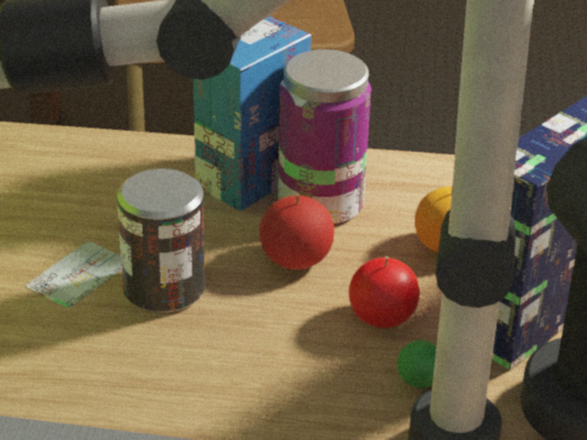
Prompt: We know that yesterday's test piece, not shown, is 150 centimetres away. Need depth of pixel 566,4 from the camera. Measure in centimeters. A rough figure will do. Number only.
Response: 377

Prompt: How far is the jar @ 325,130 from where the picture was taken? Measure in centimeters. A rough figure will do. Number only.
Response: 131

